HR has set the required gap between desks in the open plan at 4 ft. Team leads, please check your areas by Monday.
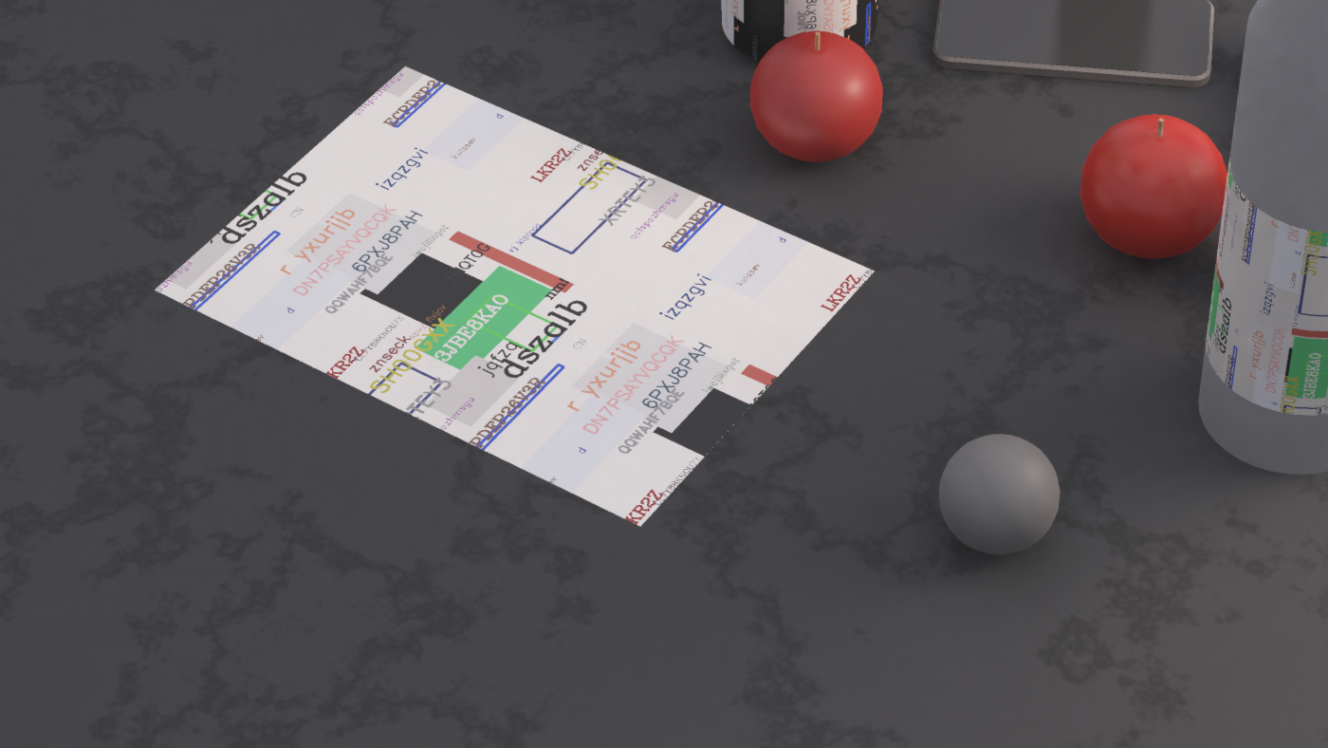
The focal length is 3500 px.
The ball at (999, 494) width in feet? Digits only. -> 0.2
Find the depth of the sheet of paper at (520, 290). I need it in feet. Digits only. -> 5.8
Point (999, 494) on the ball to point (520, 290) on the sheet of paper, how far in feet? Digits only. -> 1
